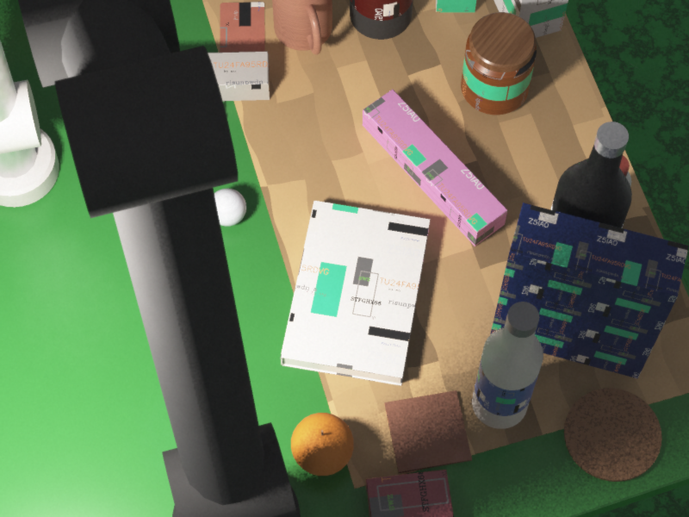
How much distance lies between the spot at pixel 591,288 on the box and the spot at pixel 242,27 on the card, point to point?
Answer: 0.6 m
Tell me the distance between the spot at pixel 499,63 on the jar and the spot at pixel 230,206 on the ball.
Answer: 0.34 m
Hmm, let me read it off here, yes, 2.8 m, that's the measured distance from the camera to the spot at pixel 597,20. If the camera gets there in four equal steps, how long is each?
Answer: 0.7 m
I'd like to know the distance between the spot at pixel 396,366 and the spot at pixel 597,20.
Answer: 1.35 m
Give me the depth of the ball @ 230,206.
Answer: 1.7 m
